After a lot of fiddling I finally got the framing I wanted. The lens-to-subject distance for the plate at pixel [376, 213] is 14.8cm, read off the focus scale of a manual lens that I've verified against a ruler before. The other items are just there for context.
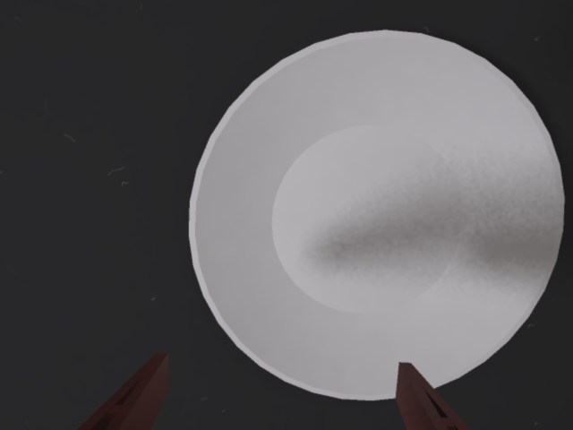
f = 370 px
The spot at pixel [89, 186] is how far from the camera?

The depth is 14.6cm.

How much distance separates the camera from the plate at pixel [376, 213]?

The camera is 14.8cm from the plate at pixel [376, 213].

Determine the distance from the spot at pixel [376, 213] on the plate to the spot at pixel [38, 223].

13.4cm

